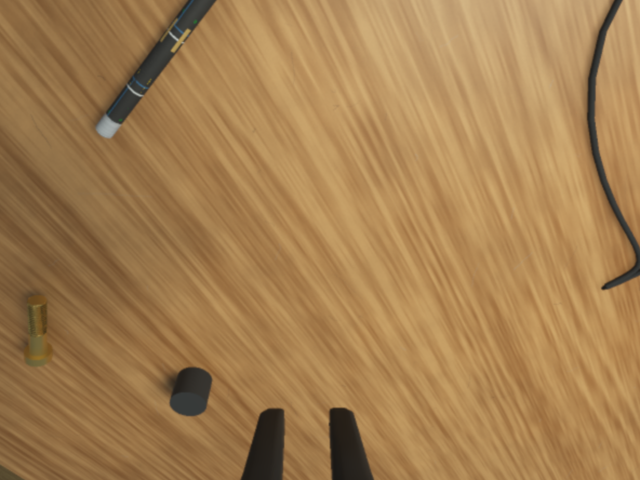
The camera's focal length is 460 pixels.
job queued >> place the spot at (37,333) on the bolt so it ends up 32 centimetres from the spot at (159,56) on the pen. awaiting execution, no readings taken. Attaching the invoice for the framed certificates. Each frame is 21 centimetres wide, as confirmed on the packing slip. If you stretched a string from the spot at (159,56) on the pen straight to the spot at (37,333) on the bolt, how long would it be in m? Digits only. 0.218
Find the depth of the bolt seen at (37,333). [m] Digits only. 0.323
